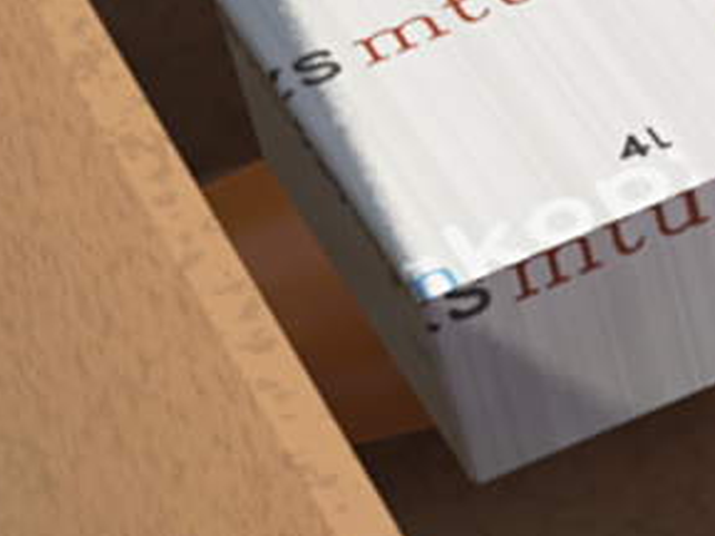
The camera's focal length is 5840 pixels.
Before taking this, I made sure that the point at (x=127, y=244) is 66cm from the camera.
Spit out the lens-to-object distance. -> 66cm
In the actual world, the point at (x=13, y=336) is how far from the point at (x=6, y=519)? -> 6.1cm
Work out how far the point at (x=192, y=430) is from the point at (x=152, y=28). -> 22.8cm
